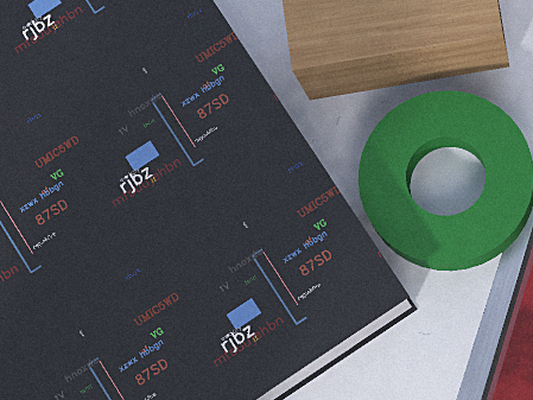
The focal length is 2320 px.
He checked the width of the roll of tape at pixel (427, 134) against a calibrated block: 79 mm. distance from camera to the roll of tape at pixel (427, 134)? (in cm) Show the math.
True span = 7.9 cm (as stated)
Endpoints: (369, 219), (525, 141)
Apparent span = √((525 − 369)² + (219 − 141)²) = 174 px
Distance = focal length × true span ÷ apparent span = 2320 × 7.9 ÷ 174 = 105.3 cm
